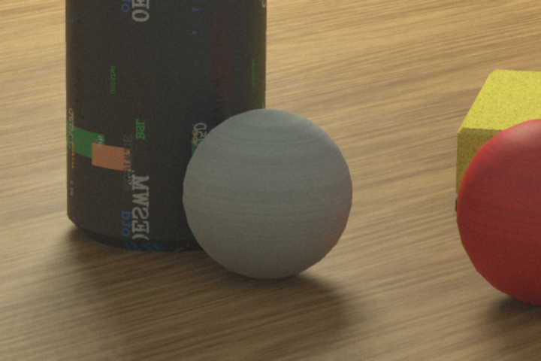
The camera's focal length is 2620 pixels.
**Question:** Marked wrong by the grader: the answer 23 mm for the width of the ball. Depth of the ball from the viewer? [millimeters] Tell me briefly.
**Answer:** About 848 mm from the camera.

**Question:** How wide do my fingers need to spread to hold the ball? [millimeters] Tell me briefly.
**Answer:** Around 56 mm across.

